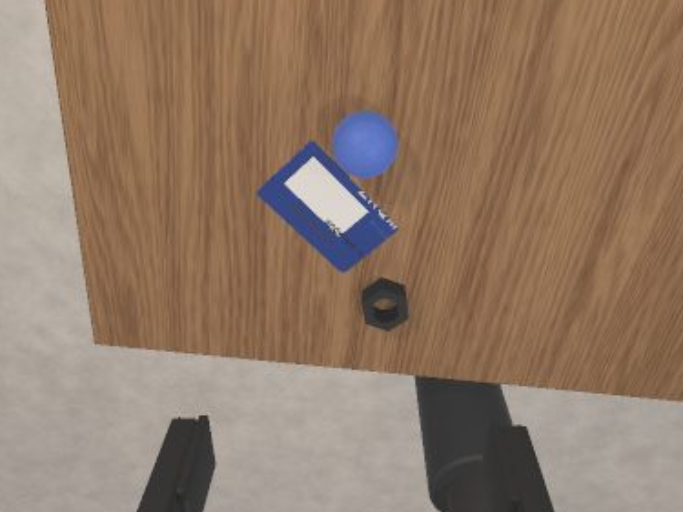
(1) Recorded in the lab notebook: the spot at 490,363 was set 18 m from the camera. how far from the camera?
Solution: Roughly 17.7 in. The 18 m figure must have the wrong number or unit.
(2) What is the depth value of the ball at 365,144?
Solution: approximately 12.8 in
